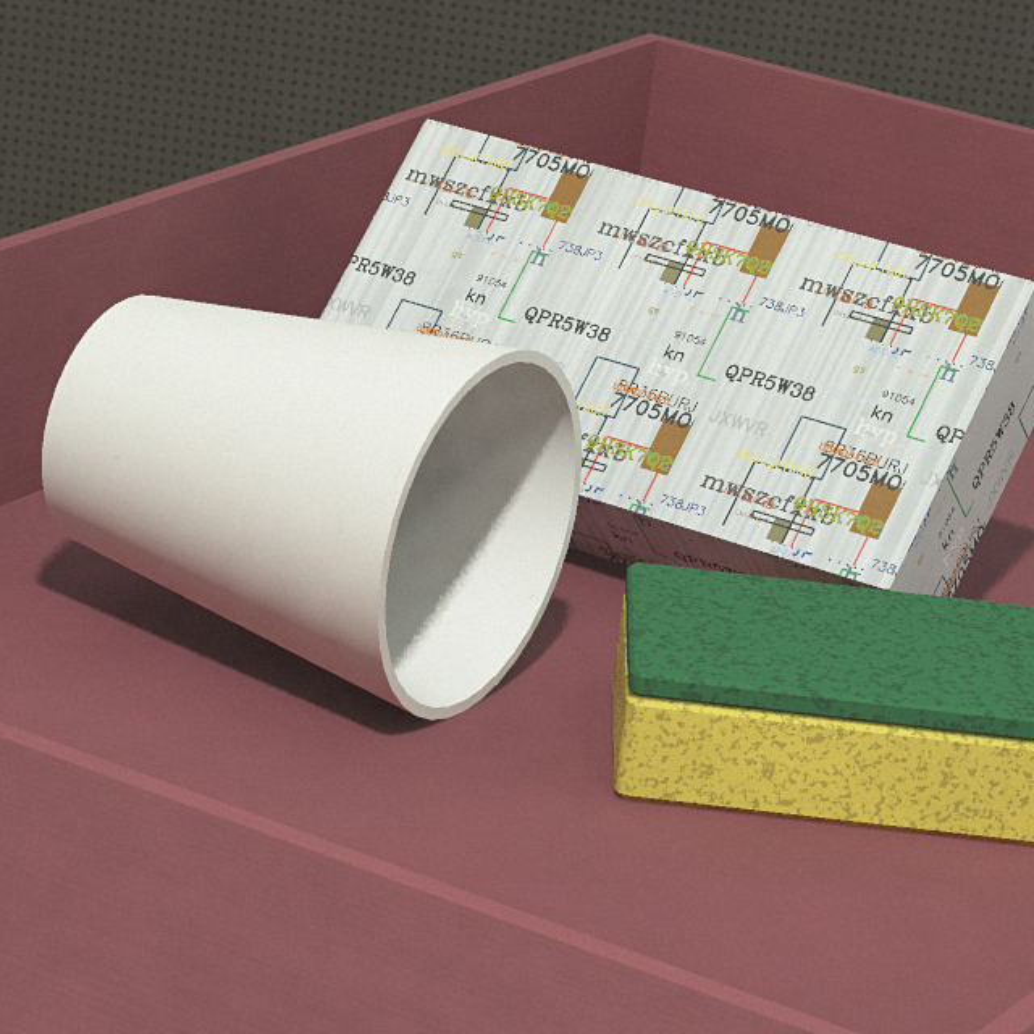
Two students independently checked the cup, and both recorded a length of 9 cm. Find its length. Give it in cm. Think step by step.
Physical size ≈ 9.0 cm, as given
No estimate is needed, so the answer is 9.0 cm.
